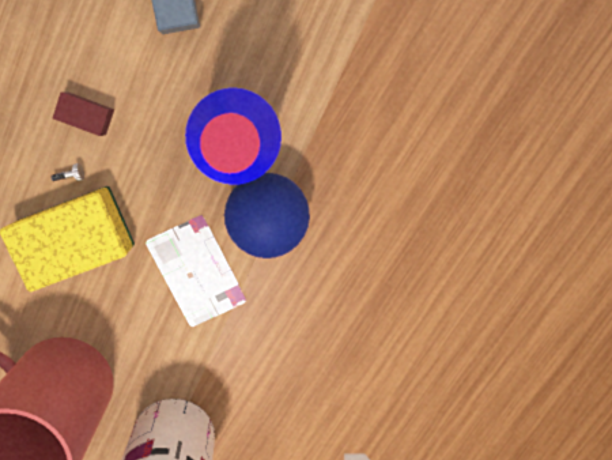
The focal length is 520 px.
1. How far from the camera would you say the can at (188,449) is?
16.3 inches
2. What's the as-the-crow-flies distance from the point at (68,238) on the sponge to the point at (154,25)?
7.1 inches
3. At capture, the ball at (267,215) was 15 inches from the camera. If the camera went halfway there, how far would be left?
7.5 inches
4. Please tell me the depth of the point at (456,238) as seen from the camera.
18.6 inches
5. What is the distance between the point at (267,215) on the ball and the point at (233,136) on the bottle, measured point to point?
4.8 inches
